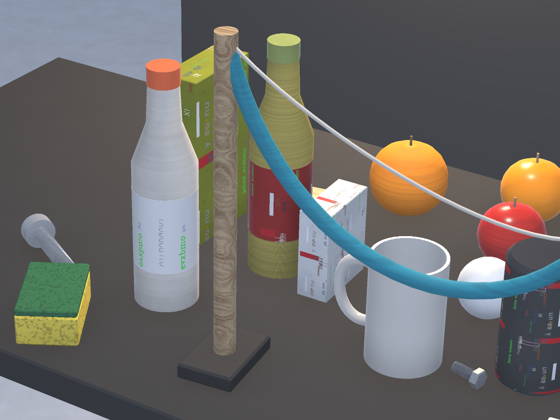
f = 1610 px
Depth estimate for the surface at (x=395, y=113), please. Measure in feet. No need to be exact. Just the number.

7

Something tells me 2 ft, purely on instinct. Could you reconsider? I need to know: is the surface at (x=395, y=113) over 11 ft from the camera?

No

